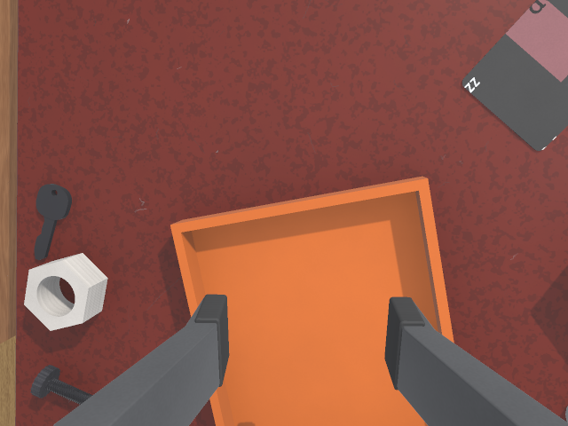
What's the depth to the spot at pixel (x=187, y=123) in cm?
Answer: 25
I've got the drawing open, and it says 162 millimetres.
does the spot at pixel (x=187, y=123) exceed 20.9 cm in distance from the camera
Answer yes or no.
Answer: No.
